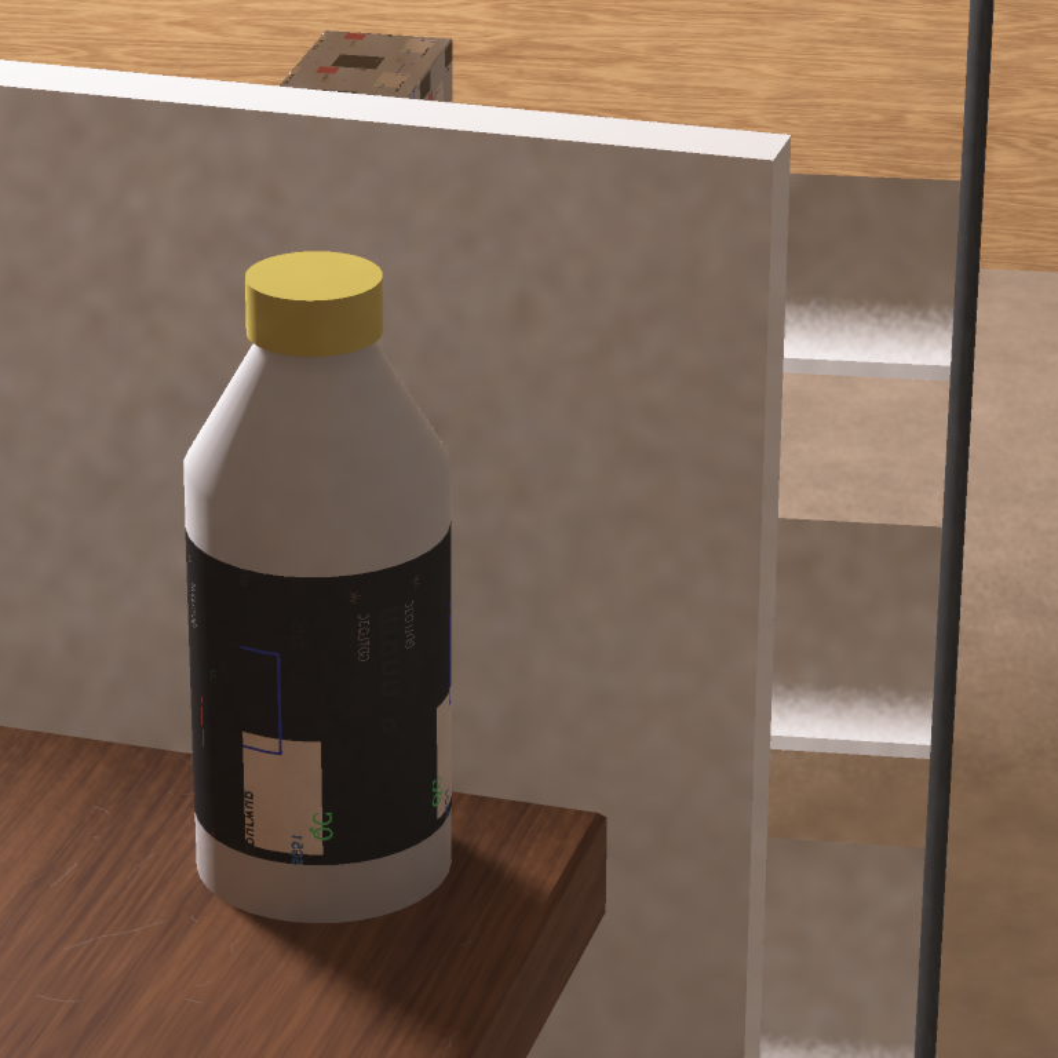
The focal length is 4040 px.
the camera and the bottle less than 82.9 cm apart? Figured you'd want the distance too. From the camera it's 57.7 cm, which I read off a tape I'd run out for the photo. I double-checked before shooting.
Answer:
yep
